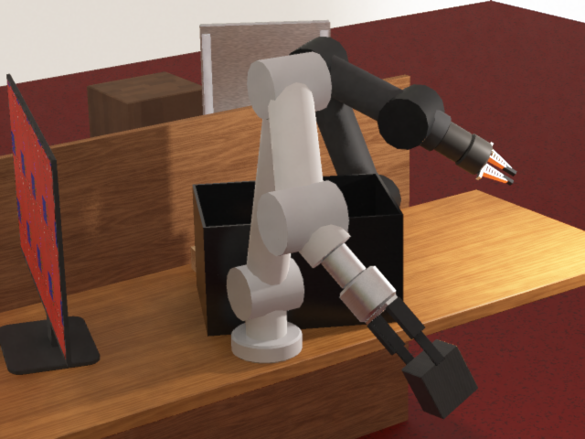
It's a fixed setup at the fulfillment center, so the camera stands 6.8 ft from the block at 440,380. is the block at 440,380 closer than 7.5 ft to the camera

yes

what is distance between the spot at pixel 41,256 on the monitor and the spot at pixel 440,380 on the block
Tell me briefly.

Straight line: 2.4 ft.

